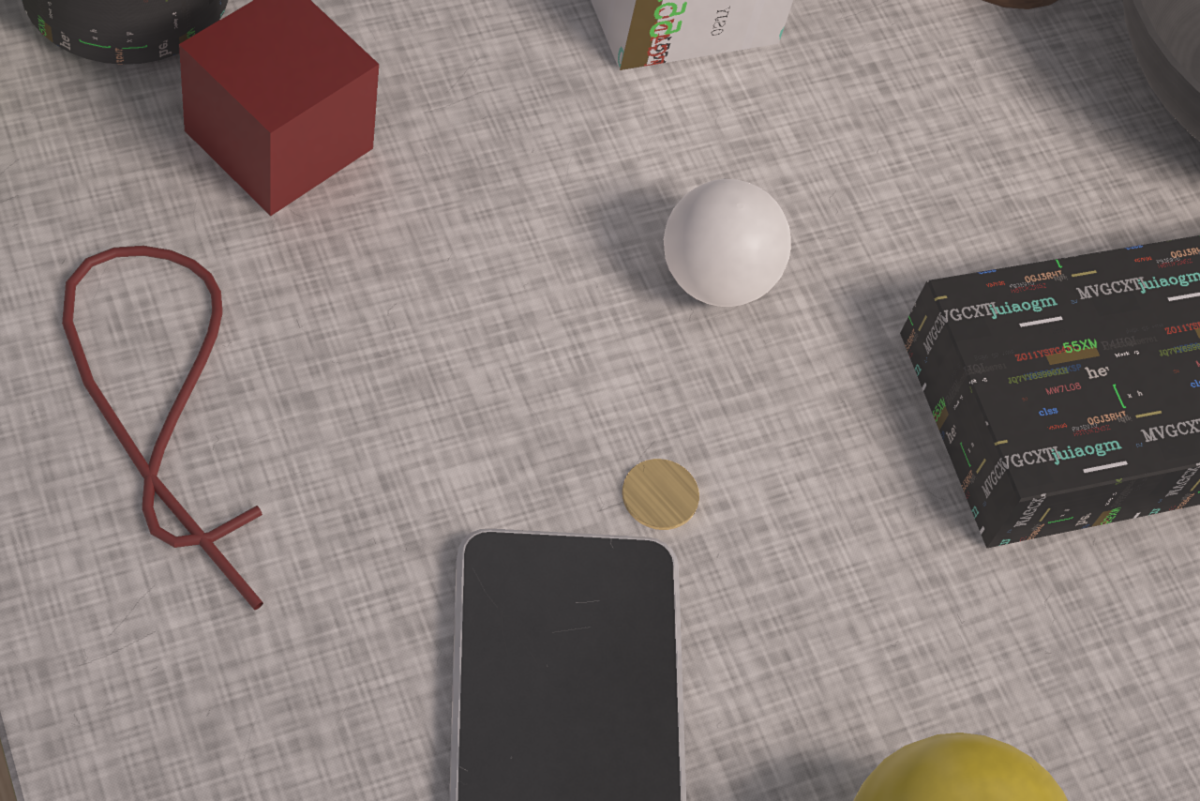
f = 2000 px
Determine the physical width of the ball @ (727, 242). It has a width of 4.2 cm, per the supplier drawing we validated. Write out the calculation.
Physical span ≈ 4.2 cm (given)
There's nothing to calculate: the width is 4.2 cm.
